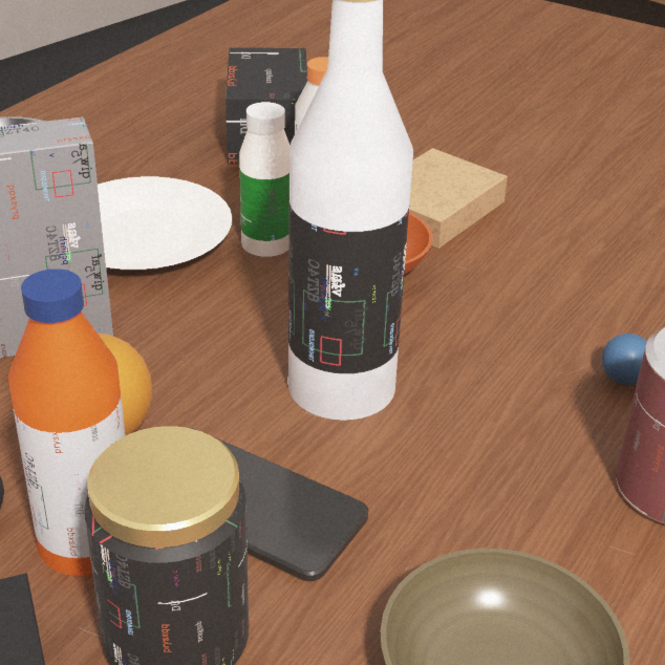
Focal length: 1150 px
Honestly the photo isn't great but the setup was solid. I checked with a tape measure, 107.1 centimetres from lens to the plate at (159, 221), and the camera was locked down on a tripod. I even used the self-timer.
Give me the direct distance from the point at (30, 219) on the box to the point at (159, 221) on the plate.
23.5 centimetres
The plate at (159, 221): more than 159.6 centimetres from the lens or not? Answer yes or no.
no
